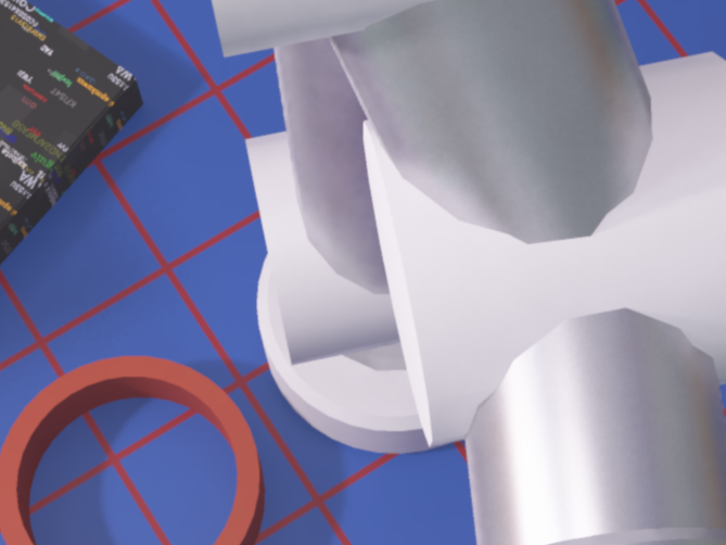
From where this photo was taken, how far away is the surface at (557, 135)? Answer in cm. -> 42.1 centimeters.
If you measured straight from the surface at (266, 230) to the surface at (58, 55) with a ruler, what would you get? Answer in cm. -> 18.4 centimeters.
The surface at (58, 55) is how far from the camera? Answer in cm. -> 79.4 centimeters.
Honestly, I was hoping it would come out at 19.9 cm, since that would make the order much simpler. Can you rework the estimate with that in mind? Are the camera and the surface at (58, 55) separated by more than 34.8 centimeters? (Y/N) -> Y.
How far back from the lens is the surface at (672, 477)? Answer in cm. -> 43 centimeters.
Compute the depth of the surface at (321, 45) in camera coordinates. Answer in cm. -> 45.4 centimeters.
